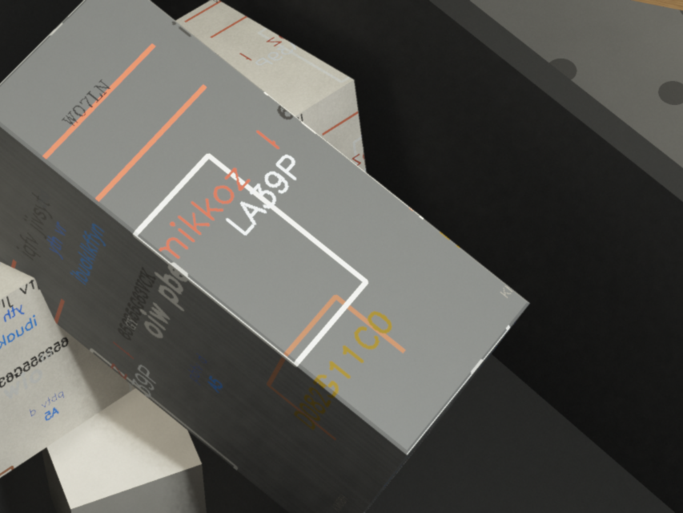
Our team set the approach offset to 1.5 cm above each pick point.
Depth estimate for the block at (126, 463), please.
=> 84 cm.
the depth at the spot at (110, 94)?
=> 74.6 cm.
